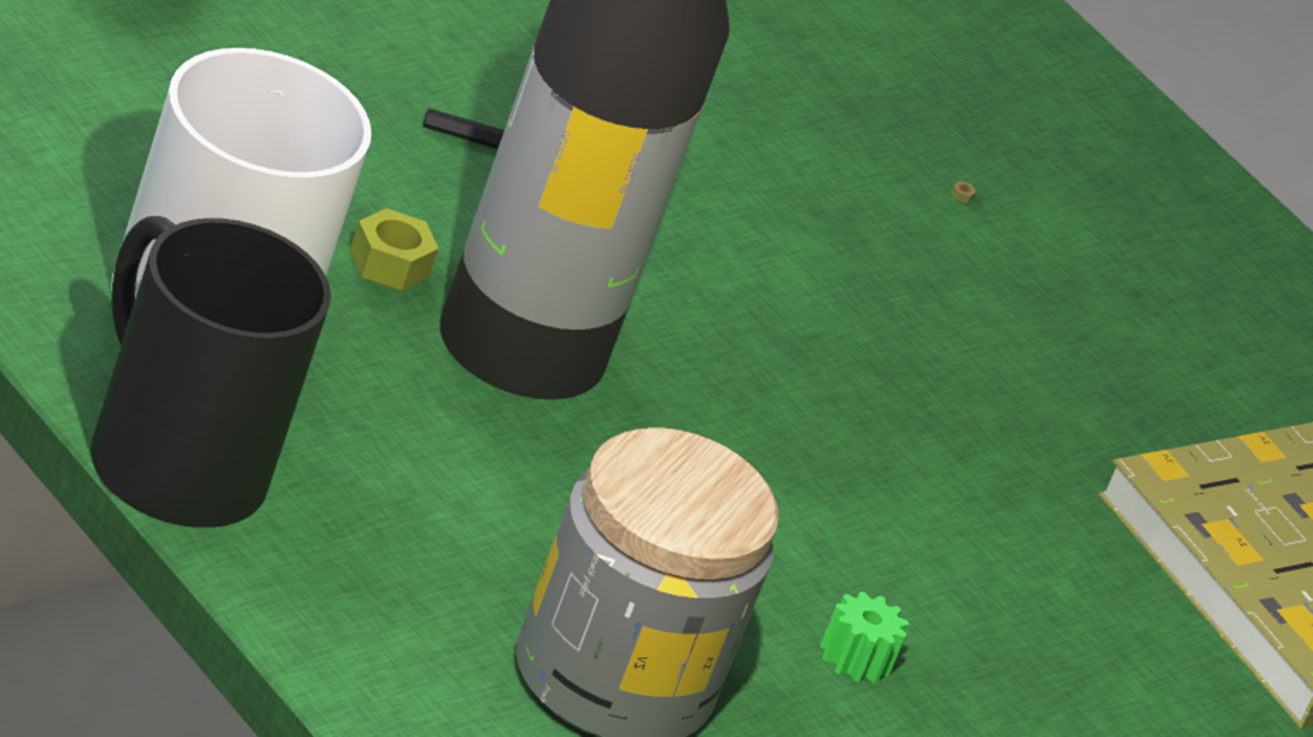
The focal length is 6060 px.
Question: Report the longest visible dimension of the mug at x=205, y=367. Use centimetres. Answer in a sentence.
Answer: The true length of the mug at x=205, y=367, not its pixel size, is 13 cm.

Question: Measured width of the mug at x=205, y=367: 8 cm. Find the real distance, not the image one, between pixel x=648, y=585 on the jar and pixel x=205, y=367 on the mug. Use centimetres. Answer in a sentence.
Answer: The 3D distance between pixel x=648, y=585 on the jar and pixel x=205, y=367 on the mug comes to 21 cm.

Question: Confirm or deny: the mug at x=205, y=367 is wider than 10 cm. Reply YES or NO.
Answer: NO

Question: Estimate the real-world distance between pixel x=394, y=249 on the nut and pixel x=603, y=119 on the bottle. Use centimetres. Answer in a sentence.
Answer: The Euclidean distance from pixel x=394, y=249 on the nut to pixel x=603, y=119 on the bottle measures 17 cm.

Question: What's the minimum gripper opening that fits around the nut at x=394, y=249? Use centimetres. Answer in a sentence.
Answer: Edge to edge, the nut at x=394, y=249 spans 4 cm.

